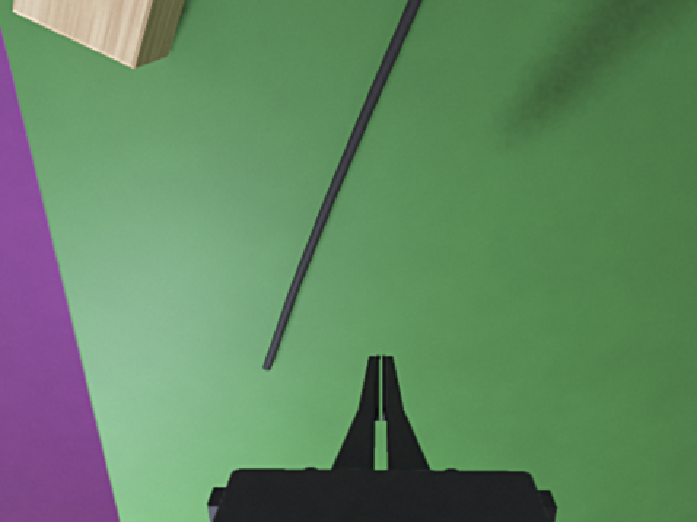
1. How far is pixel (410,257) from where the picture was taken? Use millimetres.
249 mm
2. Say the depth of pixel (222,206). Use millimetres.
230 mm
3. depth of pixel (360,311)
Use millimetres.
267 mm
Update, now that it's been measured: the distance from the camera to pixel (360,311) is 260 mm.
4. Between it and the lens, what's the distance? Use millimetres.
260 mm
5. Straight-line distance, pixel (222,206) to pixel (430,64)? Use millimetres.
119 mm
